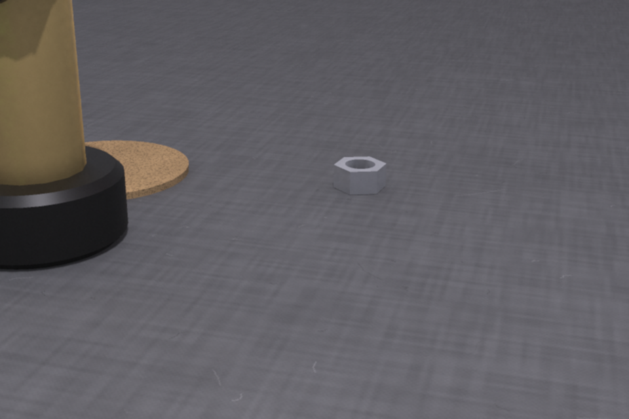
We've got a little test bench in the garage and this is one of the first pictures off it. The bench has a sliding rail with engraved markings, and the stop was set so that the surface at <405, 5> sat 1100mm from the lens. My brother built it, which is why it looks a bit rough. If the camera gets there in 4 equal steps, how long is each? That would be 275mm.
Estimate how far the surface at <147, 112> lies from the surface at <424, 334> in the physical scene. I get 350mm.
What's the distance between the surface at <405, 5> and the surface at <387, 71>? I get 373mm.
